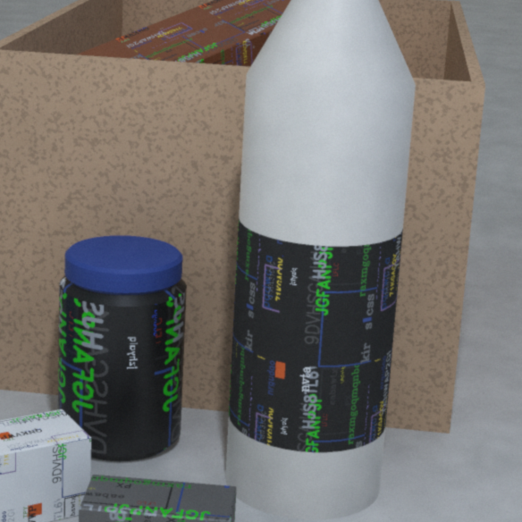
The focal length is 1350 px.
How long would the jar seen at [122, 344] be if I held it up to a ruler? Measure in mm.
132
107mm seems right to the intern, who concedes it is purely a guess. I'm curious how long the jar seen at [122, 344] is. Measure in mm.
132
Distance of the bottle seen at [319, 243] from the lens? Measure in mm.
683
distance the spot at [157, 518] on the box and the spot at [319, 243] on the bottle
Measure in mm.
161
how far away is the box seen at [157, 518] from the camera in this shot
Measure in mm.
677
